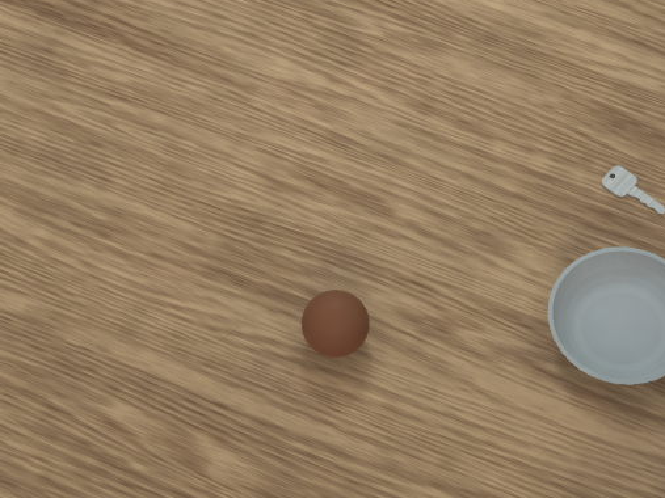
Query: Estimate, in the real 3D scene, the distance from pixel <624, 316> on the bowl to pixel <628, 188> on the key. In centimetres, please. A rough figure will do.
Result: 10 cm
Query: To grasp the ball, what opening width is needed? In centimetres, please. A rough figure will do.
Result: 4 cm
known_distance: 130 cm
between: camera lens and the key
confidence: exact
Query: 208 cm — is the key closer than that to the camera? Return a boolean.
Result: true
